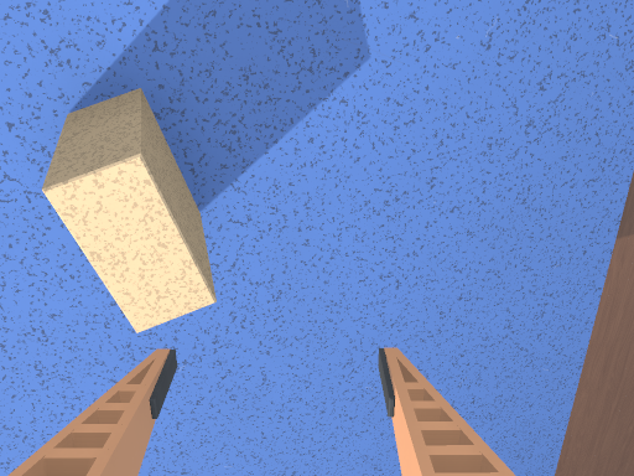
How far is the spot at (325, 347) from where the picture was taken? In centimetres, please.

36.8 cm

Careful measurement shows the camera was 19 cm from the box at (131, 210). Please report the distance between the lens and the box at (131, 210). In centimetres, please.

19 cm

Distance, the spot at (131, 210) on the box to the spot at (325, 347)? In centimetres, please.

20.7 cm

